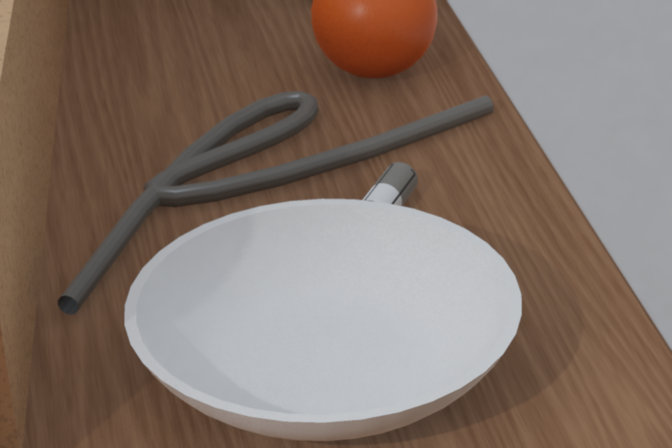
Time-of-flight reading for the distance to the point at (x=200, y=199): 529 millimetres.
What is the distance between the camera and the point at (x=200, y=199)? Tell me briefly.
The stated value is 529 millimetres.

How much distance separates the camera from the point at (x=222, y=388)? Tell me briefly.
445 millimetres from the camera.

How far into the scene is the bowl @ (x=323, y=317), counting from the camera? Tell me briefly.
472 millimetres.

